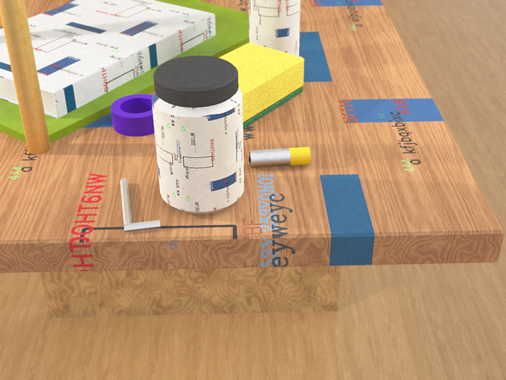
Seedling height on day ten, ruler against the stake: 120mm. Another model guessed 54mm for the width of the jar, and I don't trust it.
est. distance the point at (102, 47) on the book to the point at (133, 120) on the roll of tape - 139mm
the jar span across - 63mm
